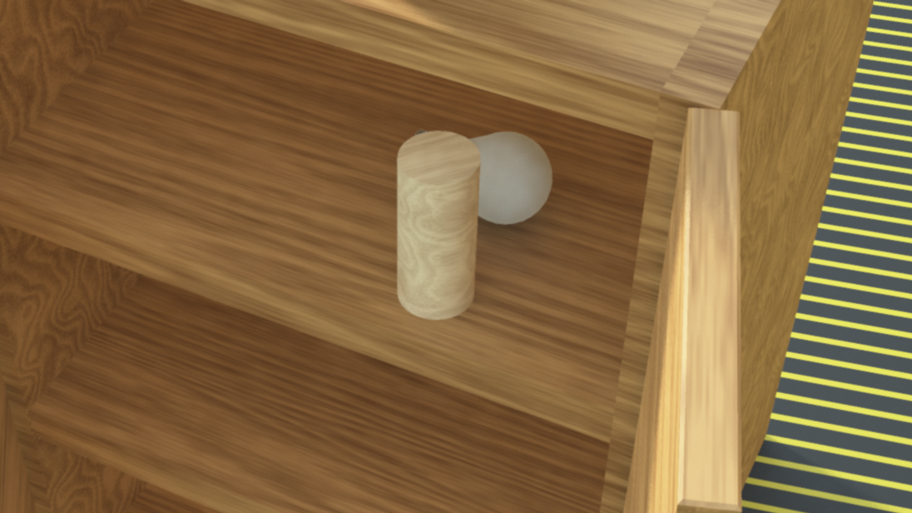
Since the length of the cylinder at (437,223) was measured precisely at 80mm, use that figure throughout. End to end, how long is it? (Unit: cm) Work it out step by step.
True size = 8.0 cm (as stated)
No estimate is needed, so the answer is 8.0 cm.
